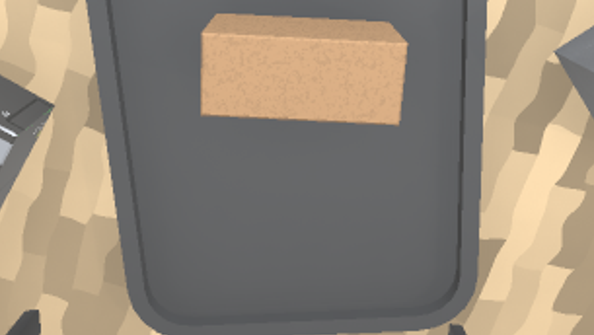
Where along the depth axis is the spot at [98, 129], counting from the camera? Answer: Roughly 28.8 centimetres.
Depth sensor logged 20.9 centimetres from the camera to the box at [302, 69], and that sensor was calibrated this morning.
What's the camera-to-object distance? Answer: 20.9 centimetres.
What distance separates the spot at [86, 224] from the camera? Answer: Roughly 28.1 centimetres.
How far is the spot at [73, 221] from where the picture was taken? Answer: Roughly 28.1 centimetres.
